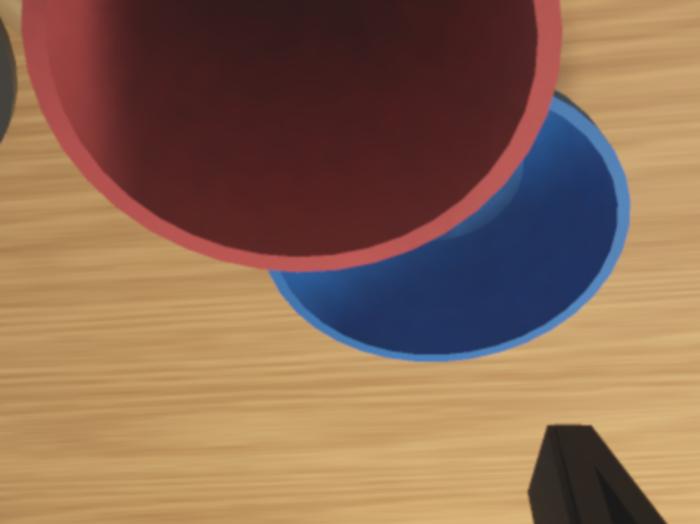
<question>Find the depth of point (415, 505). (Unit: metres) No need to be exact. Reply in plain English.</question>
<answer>I'd estimate 0.36m.</answer>
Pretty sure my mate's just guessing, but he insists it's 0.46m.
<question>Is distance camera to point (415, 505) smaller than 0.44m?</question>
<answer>Yes.</answer>
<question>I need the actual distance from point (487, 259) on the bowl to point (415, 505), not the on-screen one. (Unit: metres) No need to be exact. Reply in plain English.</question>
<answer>About 0.14m.</answer>
